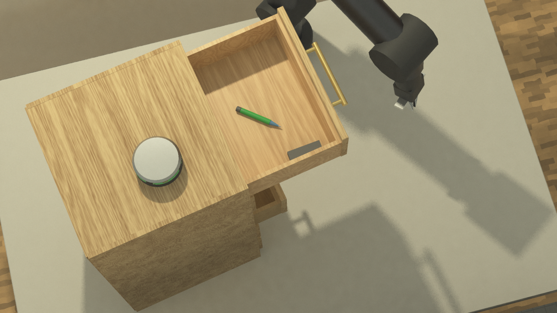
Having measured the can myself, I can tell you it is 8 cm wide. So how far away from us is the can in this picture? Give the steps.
Actual size = 8.0 cm (your figure)
Edges: (134, 170), (180, 152)
Apparent size = sqrt((180 - 134)^2 + (170 - 152)^2) = 49 px
Focal length ≈ 1110 px
Distance from the camera = focal length * actual size / apparent size = 1110 * 8.0 / 49 = 181.2 cm
